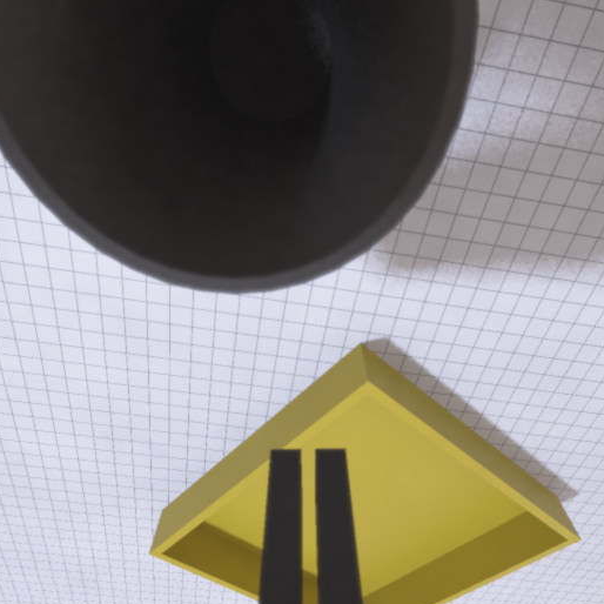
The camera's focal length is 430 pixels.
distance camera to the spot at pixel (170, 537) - 9.8 inches
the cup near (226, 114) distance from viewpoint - 5.8 inches
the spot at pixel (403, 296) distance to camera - 8 inches
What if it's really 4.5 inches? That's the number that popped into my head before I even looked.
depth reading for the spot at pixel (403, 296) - 8 inches
